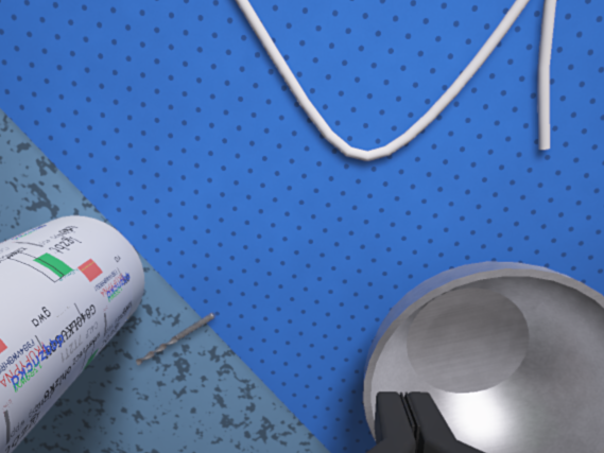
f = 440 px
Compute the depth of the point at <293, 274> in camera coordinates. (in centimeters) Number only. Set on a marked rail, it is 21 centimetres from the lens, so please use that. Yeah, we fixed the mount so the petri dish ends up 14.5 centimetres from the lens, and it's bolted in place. 21
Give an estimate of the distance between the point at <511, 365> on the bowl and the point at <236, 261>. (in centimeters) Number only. 14.3
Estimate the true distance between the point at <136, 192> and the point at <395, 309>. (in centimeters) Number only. 12.7
